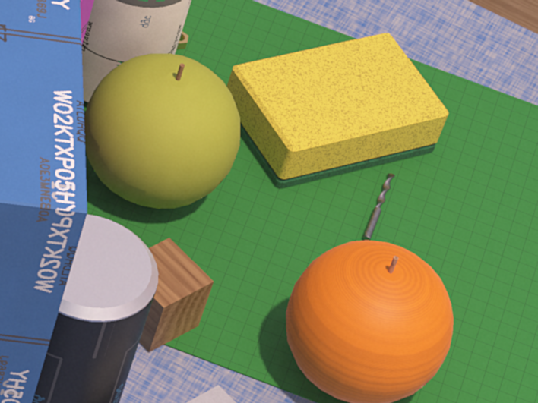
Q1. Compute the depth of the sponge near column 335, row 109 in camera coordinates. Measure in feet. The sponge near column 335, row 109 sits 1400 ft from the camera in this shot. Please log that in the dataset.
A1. Roughly 5.2 ft. The 1400 ft figure must have the wrong number or unit.

